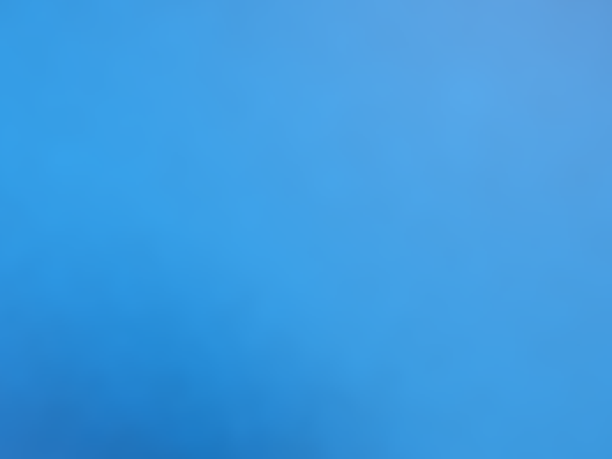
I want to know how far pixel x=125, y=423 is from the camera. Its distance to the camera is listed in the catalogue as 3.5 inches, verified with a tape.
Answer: 3.5 inches
